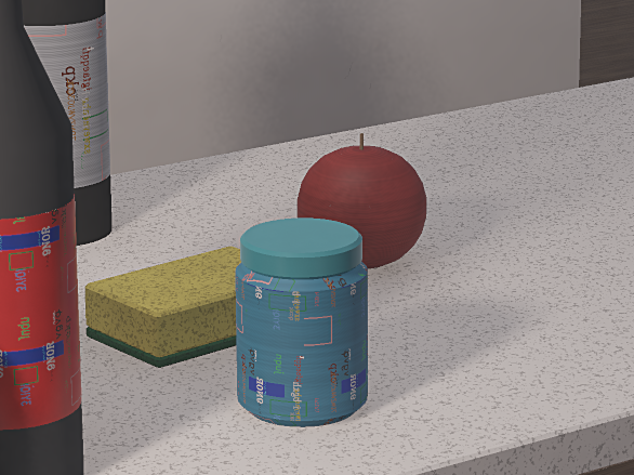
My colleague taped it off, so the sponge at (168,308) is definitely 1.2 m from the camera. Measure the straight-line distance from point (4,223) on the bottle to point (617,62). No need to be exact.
approximately 3.2 m
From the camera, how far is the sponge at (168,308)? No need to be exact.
1.2 m
